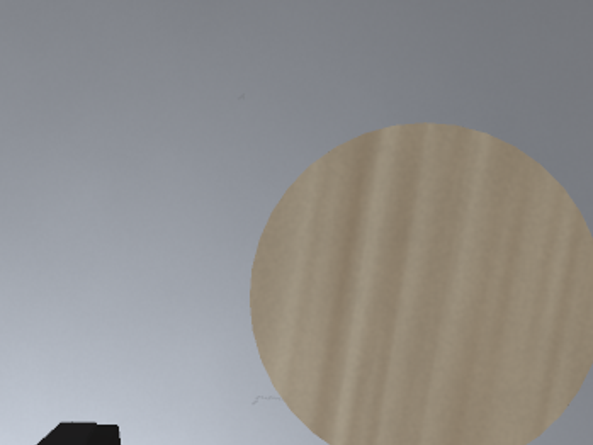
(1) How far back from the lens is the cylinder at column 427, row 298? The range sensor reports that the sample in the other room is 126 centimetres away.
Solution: 14.5 centimetres
